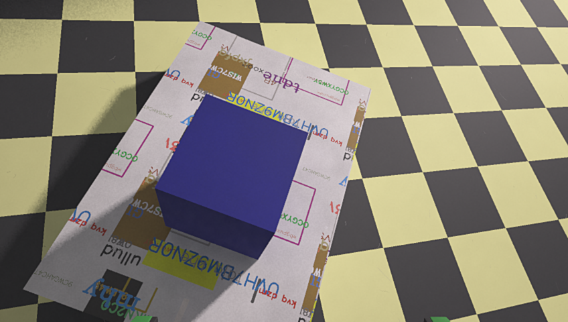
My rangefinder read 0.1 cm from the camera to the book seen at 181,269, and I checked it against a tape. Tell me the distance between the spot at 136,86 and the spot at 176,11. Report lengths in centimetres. About 8.3 cm
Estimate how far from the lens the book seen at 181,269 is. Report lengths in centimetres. That 0.1 cm doesn't fit this picture. I'd estimate 18.6 cm.
